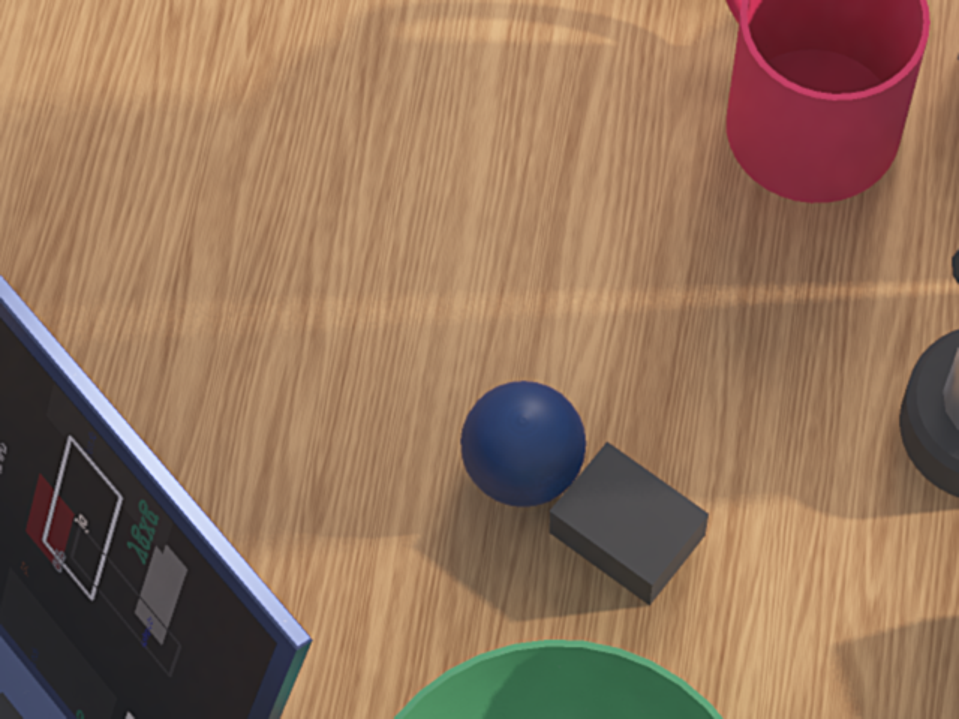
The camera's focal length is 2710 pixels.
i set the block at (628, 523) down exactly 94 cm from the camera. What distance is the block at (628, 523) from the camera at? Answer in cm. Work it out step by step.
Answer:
Depth ≈ 94.0 cm (as stated)
Answer: 94.0 cm
